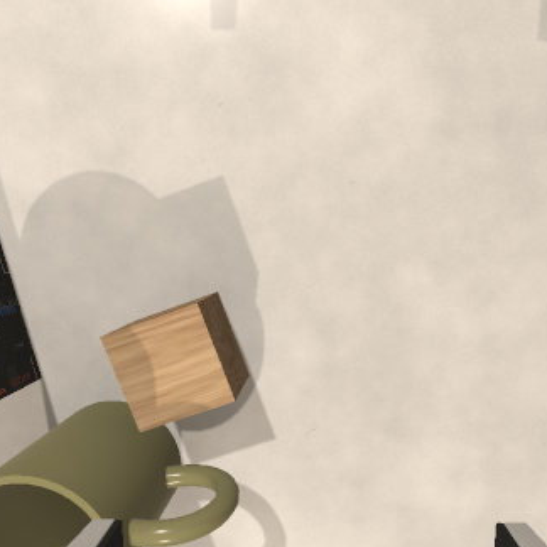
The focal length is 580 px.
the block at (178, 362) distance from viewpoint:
23 centimetres
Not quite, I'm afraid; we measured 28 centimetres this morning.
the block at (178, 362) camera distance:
28 centimetres
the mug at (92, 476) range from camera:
25 centimetres
